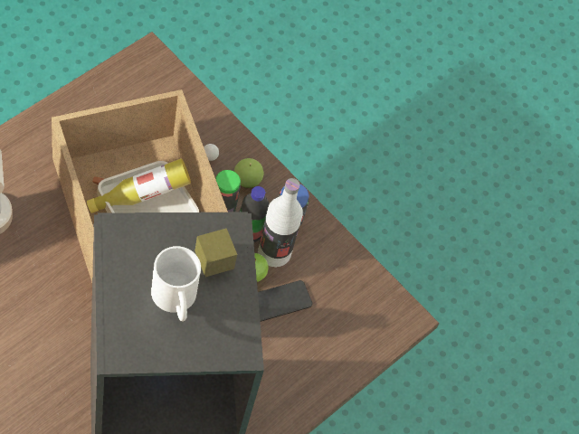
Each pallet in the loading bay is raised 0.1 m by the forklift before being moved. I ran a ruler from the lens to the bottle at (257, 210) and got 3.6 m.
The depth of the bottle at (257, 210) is 3.6 m.
